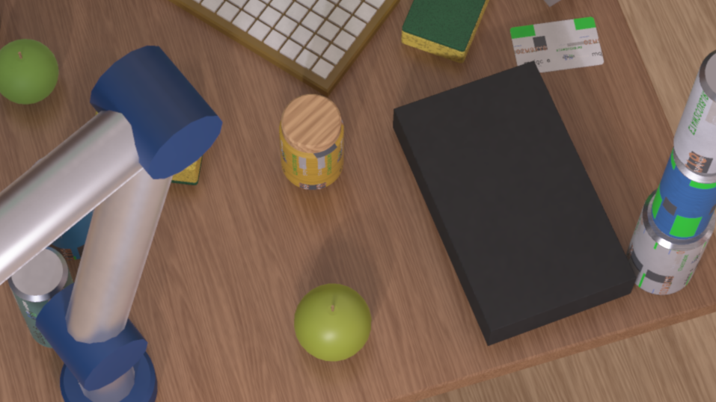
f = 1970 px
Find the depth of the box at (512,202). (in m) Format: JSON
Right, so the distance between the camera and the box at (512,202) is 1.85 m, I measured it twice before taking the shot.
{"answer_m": 1.85}
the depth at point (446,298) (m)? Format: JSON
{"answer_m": 1.86}
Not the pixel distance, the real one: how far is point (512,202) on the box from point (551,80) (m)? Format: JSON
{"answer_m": 0.16}
